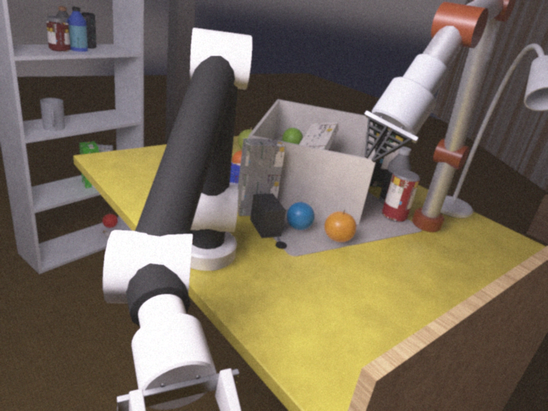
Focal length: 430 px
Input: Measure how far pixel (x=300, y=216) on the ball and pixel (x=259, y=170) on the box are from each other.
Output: 5.4 inches
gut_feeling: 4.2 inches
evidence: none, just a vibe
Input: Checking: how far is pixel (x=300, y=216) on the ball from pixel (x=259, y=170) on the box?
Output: 5.4 inches
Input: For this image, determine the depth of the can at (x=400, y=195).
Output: 42.1 inches
